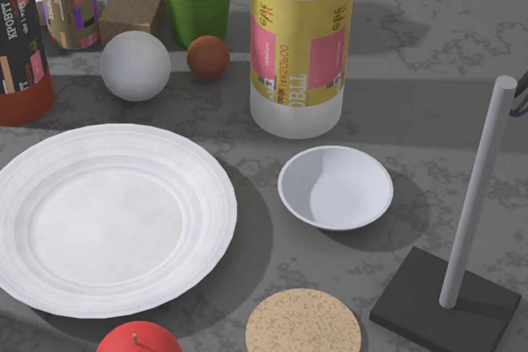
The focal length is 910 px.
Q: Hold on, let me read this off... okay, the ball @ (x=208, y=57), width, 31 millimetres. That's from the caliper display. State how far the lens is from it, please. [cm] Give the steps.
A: Actual size ≈ 3.1 cm (from the question)
Edges: (186, 57), (229, 57)
Apparent size = 229 - 186 = 43 px
Distance = focal length × actual size / apparent size = 910 × 3.1 / 43 = 65.6 cm
